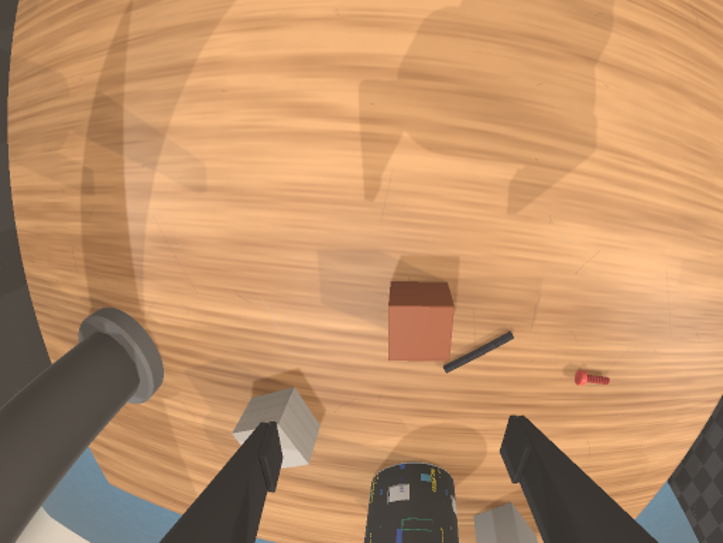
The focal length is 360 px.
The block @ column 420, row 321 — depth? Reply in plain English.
7.5 inches.
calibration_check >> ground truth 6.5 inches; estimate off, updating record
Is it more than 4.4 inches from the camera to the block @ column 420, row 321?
yes
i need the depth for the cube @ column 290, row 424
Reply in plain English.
Depth: 7.9 inches.
